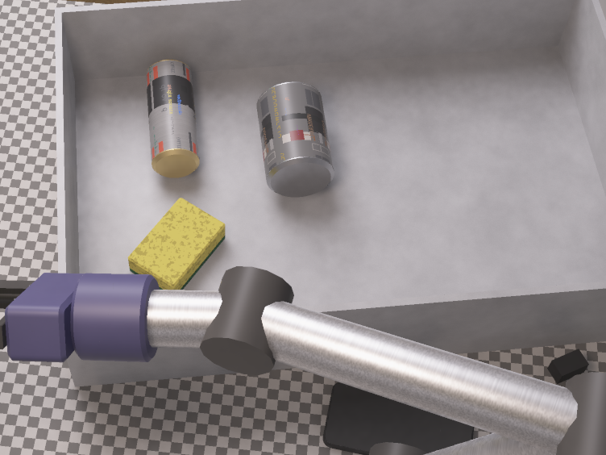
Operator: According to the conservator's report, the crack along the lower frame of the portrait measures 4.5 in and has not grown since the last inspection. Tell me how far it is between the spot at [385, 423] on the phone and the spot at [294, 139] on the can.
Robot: 12.3 in
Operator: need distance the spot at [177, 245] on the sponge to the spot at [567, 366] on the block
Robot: 16.4 in
